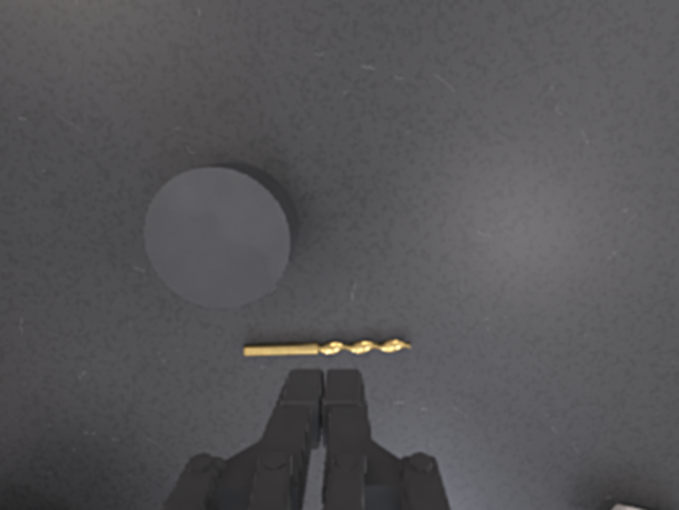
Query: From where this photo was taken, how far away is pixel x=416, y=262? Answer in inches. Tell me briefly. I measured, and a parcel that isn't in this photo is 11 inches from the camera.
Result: About 8 inches.
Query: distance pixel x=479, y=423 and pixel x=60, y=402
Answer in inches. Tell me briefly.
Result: About 8.5 inches.
